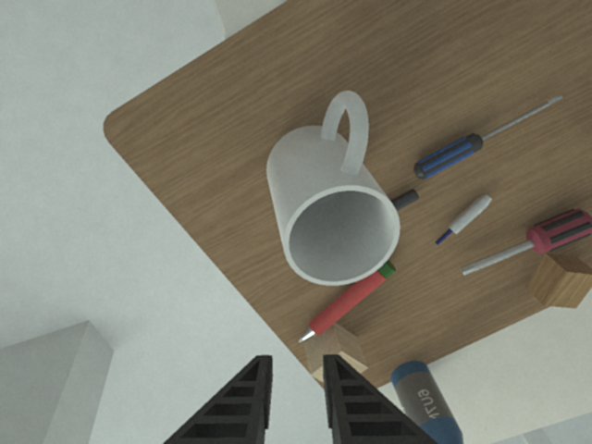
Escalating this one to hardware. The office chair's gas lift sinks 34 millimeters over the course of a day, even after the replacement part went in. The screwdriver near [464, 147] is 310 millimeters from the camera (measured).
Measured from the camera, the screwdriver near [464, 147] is 310 millimeters away.
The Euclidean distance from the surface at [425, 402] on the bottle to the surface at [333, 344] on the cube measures 119 millimeters.
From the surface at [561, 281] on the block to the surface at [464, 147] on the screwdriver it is 177 millimeters.
